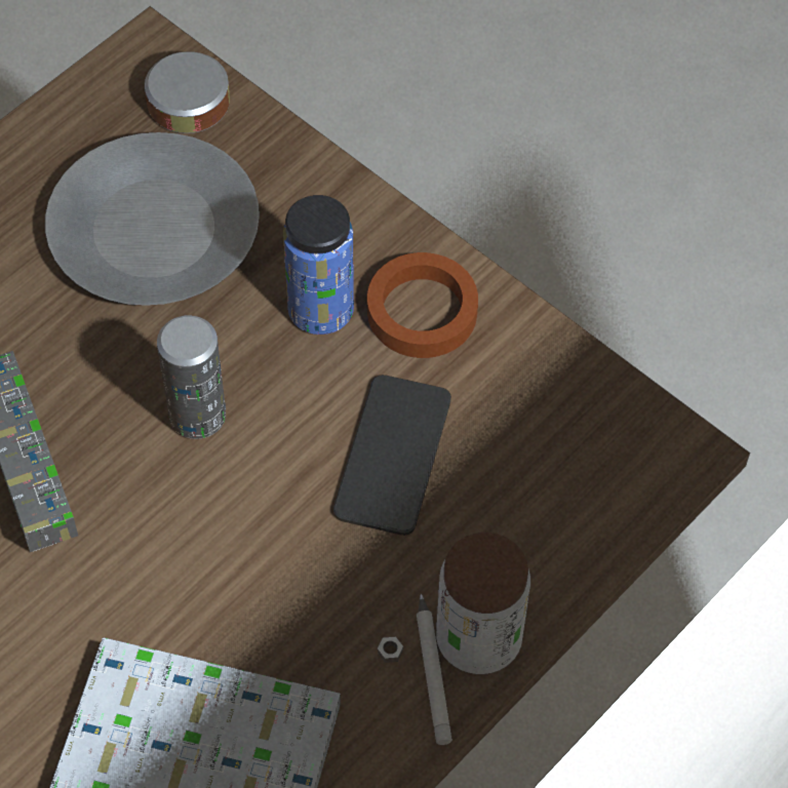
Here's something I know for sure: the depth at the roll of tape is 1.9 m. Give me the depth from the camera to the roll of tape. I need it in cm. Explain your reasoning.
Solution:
Depth ≈ 190.0 cm (as stated)
No estimate is needed, so the answer is 190.0 cm.
